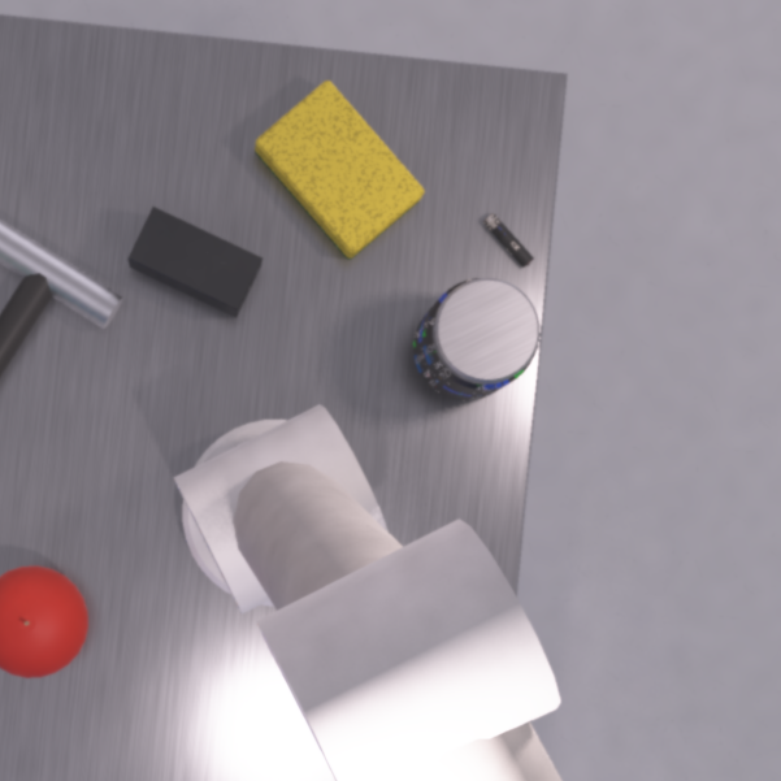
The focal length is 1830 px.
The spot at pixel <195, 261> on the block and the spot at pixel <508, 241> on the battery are 0.23 m apart.
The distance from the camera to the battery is 1.3 m.
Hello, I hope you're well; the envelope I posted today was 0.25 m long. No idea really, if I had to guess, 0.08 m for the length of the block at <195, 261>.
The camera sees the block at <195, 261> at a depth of 1.27 m.
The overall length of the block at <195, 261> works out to 0.09 m.
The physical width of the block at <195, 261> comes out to 0.05 m.
